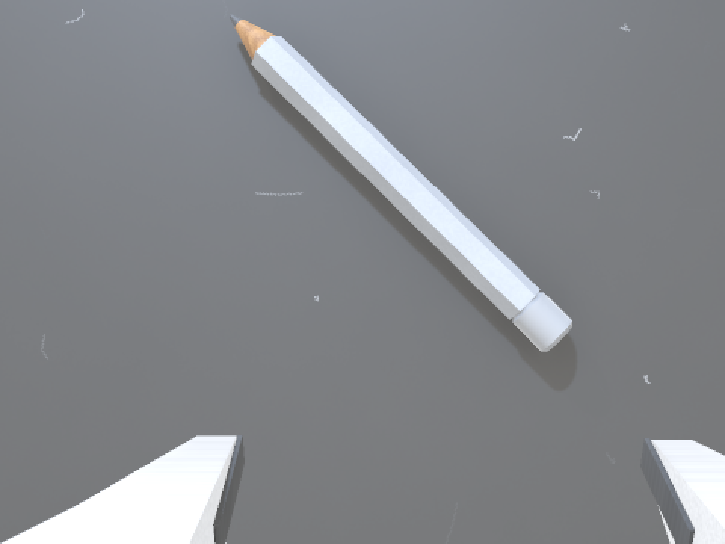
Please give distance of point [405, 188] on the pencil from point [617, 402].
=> 0.075 m
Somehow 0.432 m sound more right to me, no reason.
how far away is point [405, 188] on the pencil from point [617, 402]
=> 0.075 m
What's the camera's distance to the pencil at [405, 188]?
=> 0.214 m
